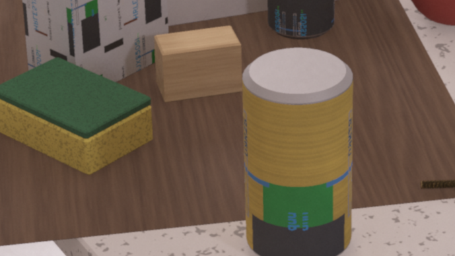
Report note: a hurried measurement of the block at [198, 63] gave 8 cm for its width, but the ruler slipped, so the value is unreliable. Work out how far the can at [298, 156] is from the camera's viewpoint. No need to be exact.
95 cm or so.

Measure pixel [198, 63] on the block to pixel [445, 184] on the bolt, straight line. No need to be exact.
approx 21 cm

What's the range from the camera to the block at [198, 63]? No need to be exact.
117 cm.

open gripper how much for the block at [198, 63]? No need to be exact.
roughly 6 cm

